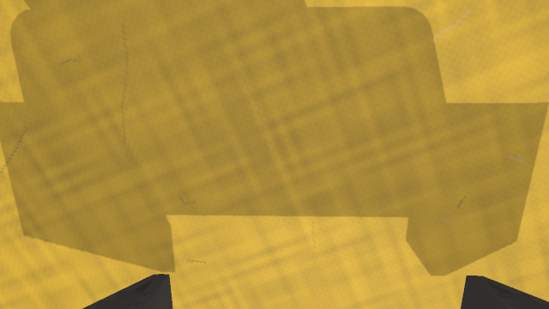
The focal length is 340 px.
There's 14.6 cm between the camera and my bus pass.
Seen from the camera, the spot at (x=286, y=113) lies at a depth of 9.8 cm.
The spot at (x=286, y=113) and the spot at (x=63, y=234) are 8.2 cm apart.
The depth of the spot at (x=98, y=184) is 10.6 cm.
